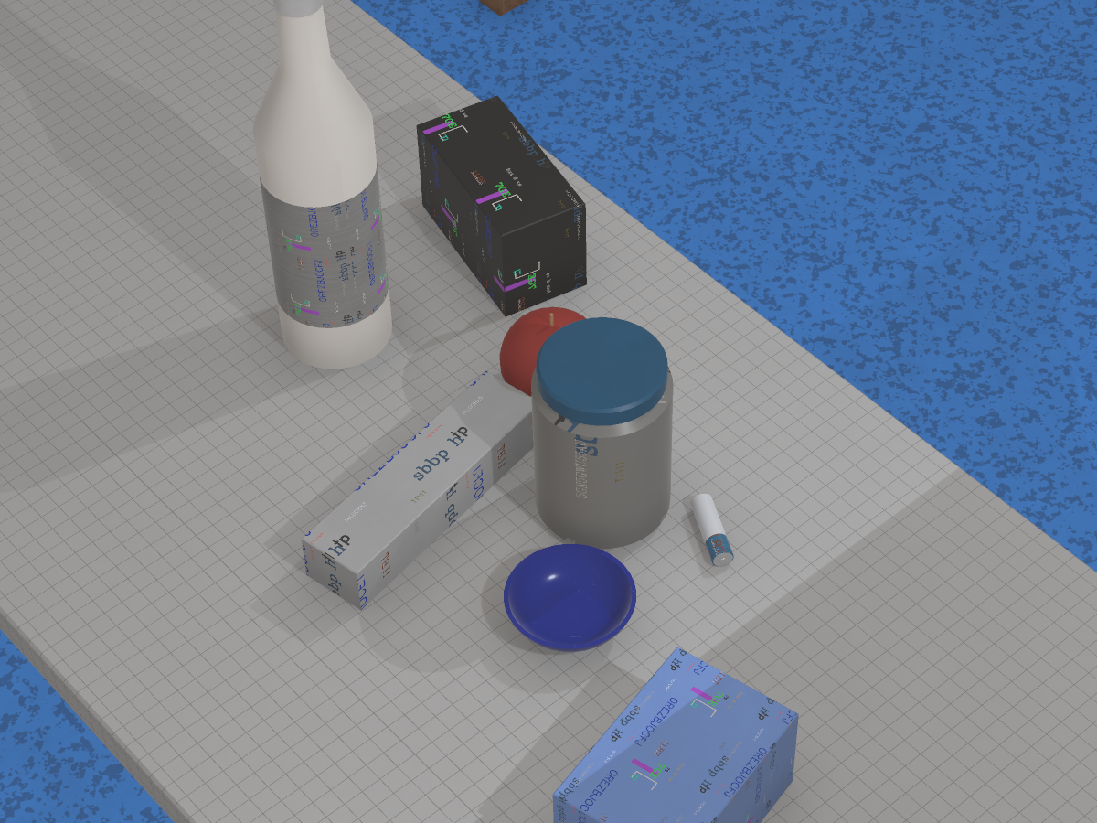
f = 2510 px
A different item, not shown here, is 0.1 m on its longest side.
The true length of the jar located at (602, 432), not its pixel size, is 0.15 m.
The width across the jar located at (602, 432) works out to 0.08 m.
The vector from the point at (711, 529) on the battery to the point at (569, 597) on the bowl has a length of 0.1 m.
